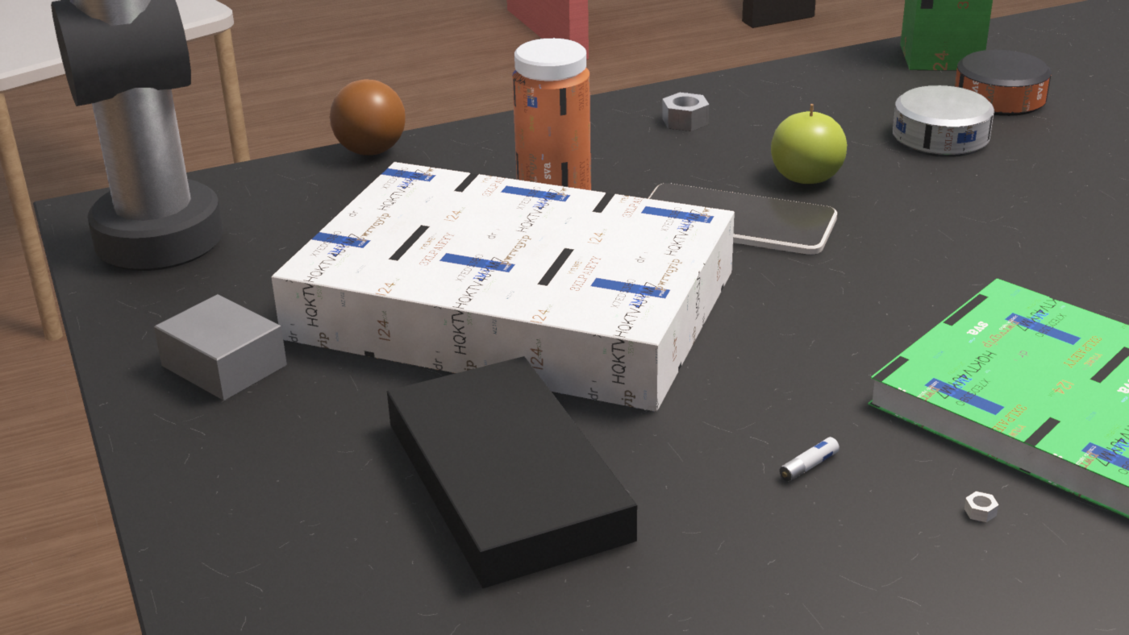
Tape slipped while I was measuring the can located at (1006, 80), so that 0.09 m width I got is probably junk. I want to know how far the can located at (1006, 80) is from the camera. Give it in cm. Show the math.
True size ≈ 8.4 cm
Opposite edges: (956, 76), (1048, 89)
Size in the image = √((1048 - 956)² + (89 - 76)²) = 93 px
Focal length ≈ 1420 px
Distance = focal length · true size / size in the image = 1420 · 8.4 / 93 = 128.3 cm
